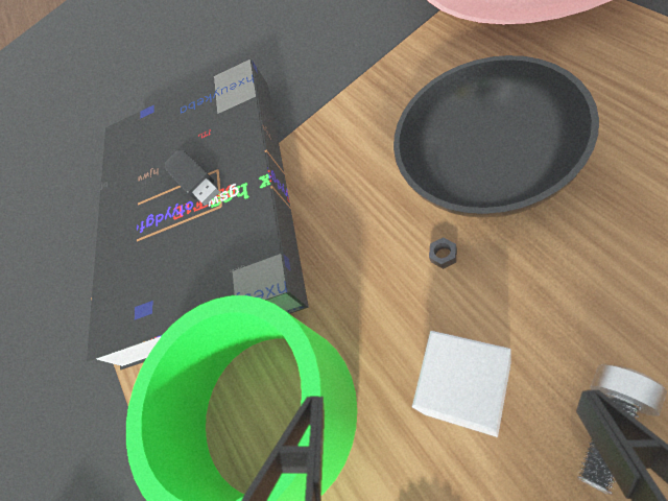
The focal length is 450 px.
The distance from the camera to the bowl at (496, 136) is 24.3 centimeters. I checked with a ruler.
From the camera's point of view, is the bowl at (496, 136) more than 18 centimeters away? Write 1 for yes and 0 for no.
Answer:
1
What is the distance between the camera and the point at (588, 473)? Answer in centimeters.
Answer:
16.1 centimeters.
